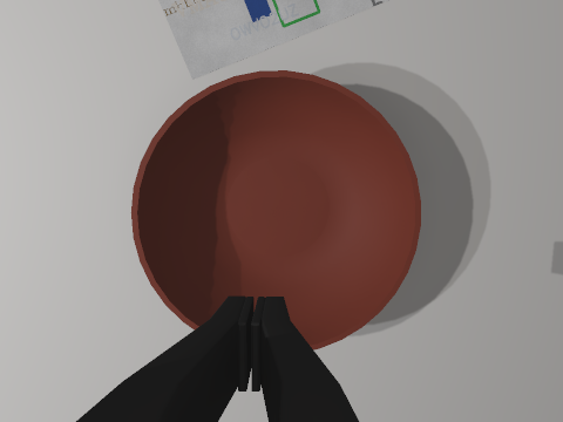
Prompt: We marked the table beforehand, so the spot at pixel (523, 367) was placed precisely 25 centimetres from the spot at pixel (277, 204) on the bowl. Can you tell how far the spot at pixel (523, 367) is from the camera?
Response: 40.3 centimetres from the camera.

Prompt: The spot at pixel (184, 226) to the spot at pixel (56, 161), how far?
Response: I get 10.7 centimetres.

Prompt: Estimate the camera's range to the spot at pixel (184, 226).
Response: 36 centimetres from the camera.

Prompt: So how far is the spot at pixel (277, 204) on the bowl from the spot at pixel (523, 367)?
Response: That's given as 25 centimetres.

